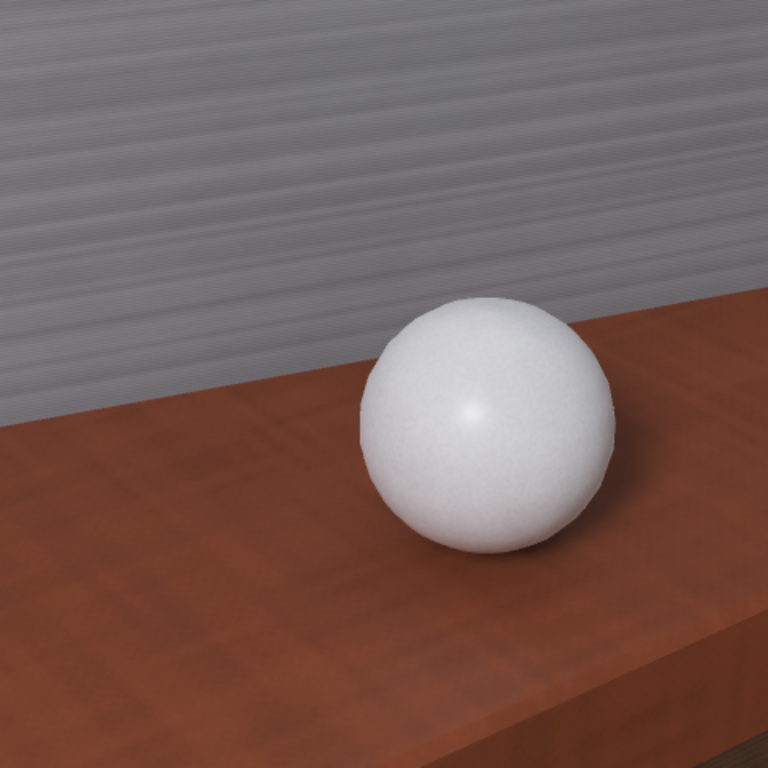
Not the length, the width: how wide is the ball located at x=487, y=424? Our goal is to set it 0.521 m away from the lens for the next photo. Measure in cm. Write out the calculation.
Depth ≈ 33.9 cm
Opposite edges: (360, 425), (615, 425)
Apparent size = 615 - 360 = 255 px
Focal length ≈ 2070 px
Physical size = depth * apparent size / focal length = 33.9 * 255 / 2070 = 4.2 cm
